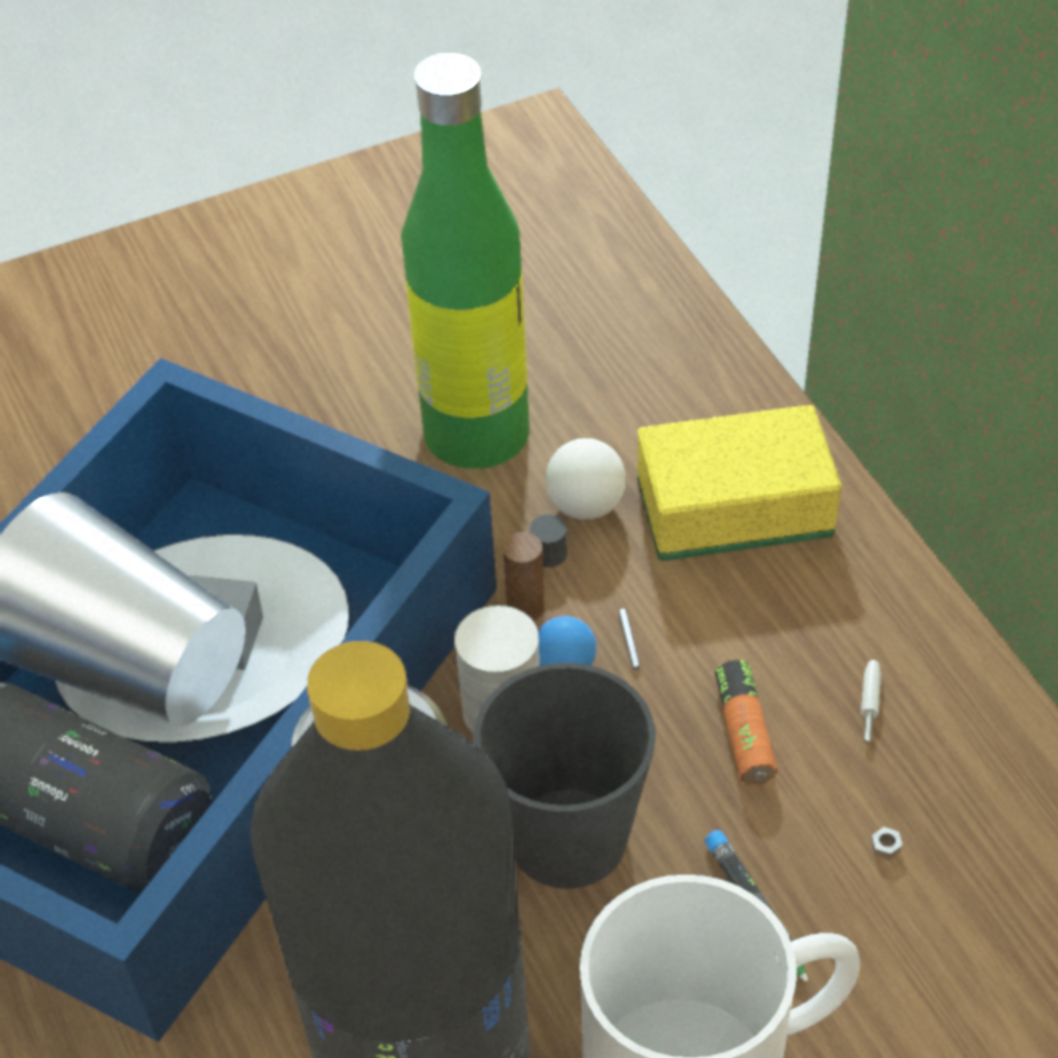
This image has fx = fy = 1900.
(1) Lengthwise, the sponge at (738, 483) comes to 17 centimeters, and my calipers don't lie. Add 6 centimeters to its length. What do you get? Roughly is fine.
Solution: 23 centimeters
